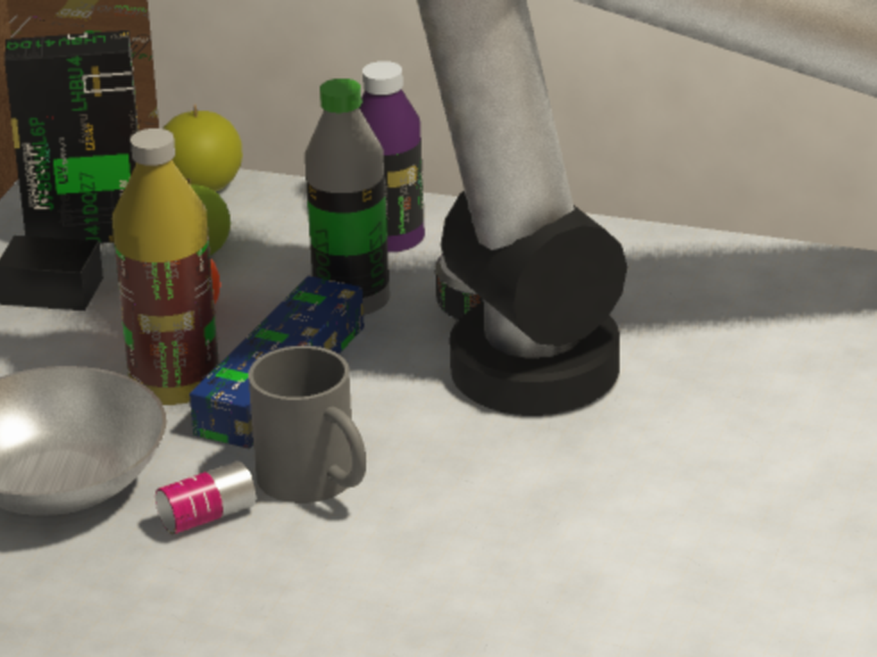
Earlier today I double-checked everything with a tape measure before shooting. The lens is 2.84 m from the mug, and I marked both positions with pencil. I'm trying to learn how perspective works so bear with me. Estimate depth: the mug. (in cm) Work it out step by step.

Distance from the camera: about 284.0 cm (given)
No estimate is needed, so the answer is 284.0 cm.
